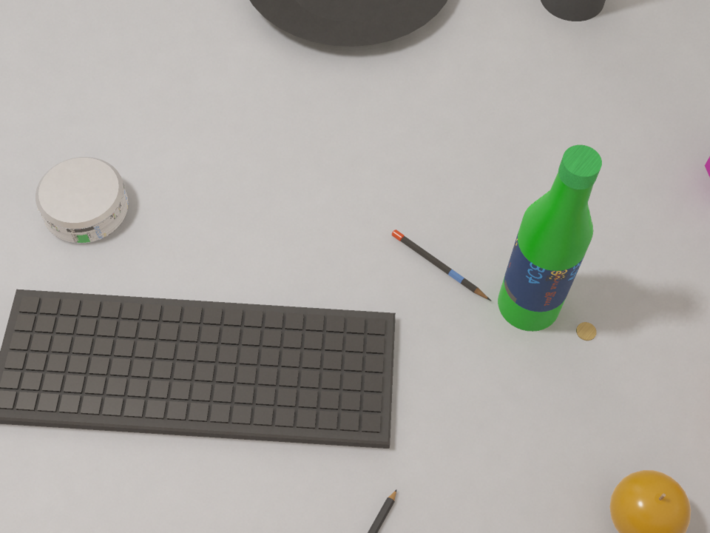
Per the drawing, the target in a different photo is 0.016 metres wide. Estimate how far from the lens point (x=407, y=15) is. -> ~1.121 metres.
